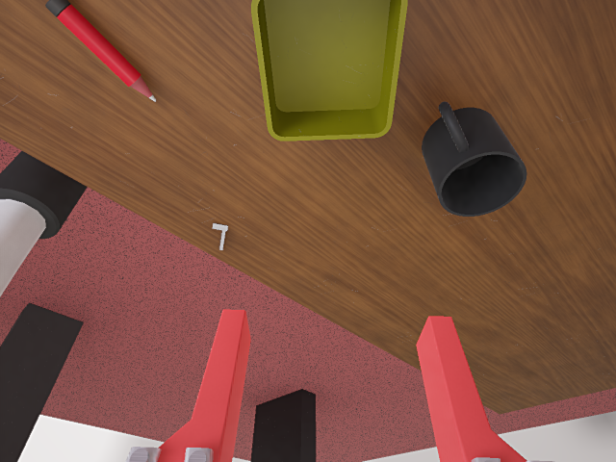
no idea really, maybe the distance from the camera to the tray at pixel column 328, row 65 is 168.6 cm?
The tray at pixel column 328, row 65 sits 34.3 cm from the camera.
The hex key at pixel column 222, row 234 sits 50.5 cm from the camera.
